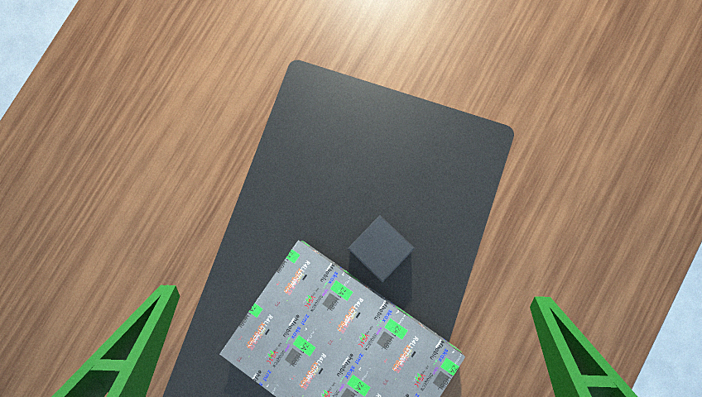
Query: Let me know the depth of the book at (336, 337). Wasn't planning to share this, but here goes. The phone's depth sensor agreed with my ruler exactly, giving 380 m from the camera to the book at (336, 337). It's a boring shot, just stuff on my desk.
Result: 380 m can't be right. It looks like about 380 mm.
